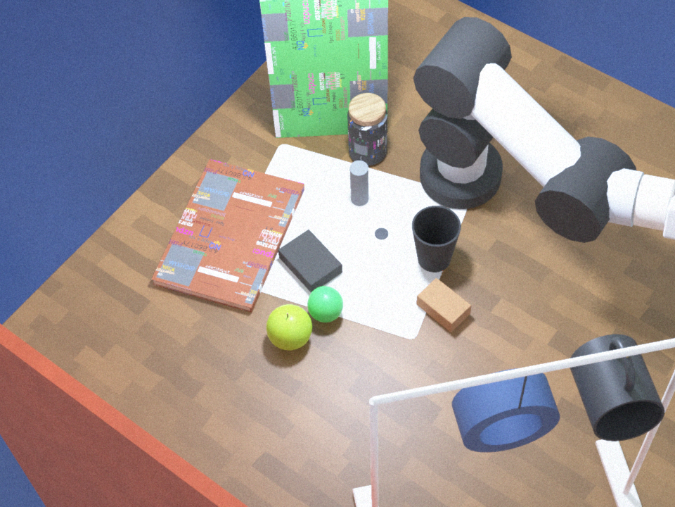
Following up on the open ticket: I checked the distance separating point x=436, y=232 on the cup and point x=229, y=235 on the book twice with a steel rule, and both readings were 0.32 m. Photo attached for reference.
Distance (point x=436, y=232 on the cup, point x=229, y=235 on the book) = 0.32 m
